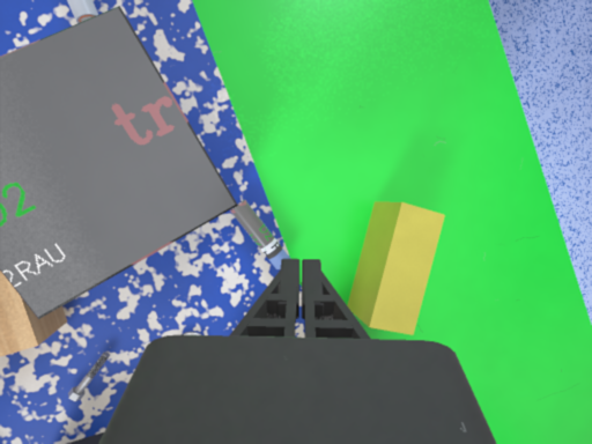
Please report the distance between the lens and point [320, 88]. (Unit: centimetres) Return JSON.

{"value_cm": 19}

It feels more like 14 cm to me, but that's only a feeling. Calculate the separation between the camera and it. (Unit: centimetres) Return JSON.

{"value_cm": 19}

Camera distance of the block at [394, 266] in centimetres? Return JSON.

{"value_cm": 17.4}

